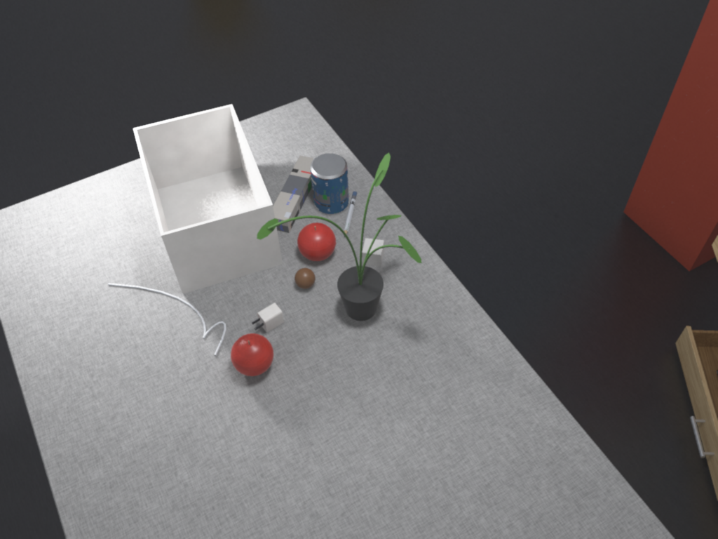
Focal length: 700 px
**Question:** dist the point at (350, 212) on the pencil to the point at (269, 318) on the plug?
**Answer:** 1 foot

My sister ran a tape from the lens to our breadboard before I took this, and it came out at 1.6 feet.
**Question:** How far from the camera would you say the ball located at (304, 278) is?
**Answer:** 4.3 feet

